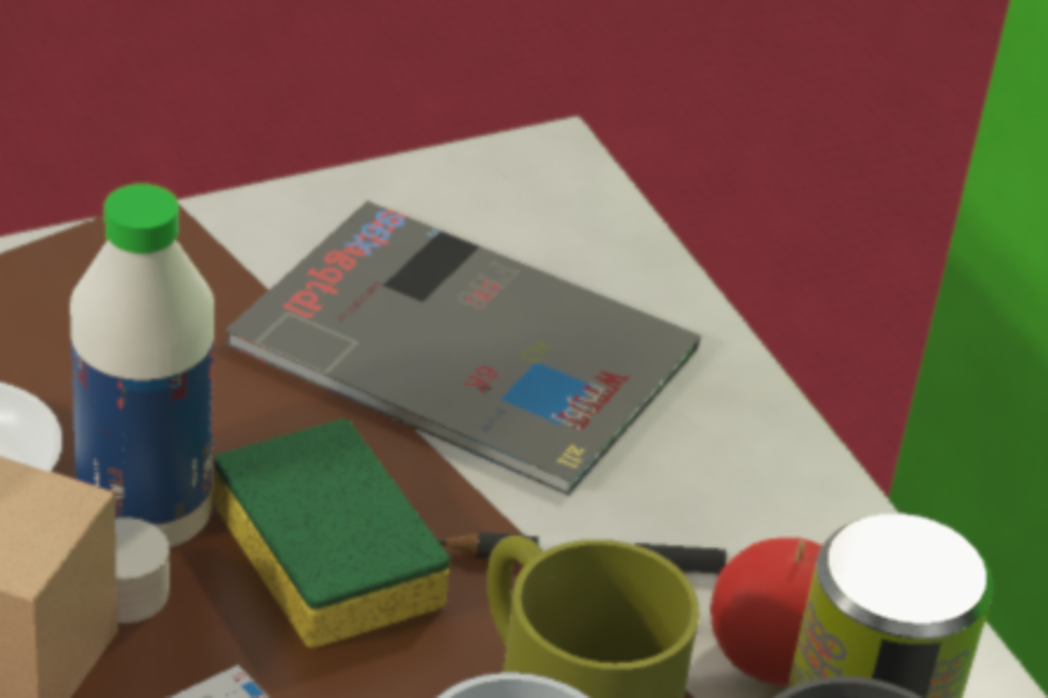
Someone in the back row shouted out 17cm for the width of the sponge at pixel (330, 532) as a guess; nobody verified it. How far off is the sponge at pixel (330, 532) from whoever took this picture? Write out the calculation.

Real size ≈ 7.3 cm
Opposite edges: (262, 574), (396, 486)
Apparent size = √((396 - 262)² + (574 - 486)²) = 160 px
Focal length ≈ 2740 px
Depth = focal length · real size / apparent size = 2740 · 7.3 / 160 = 125.0 cm
